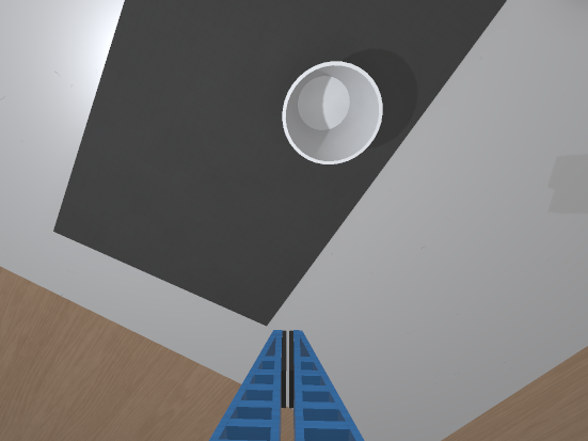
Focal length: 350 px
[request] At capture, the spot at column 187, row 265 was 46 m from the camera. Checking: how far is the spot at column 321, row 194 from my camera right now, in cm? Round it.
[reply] 42 centimetres
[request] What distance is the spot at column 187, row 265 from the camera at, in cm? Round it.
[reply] That 46 m doesn't fit this picture. I'd estimate 46 centimetres.
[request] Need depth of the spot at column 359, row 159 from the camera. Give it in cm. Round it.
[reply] 40 centimetres
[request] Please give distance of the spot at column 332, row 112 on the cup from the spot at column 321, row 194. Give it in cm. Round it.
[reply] 10 centimetres
